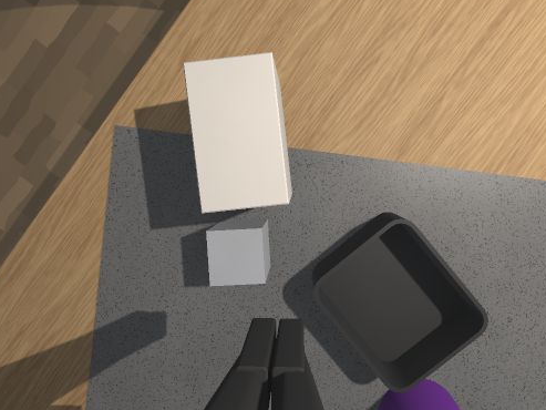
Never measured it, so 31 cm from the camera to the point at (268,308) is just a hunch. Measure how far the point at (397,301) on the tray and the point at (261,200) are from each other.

My estimate is 15.3 cm.

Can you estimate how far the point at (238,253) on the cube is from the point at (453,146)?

Approximately 18.8 cm.

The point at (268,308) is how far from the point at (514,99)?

26.1 cm or so.

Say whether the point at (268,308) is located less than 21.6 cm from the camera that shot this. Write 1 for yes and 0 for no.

0

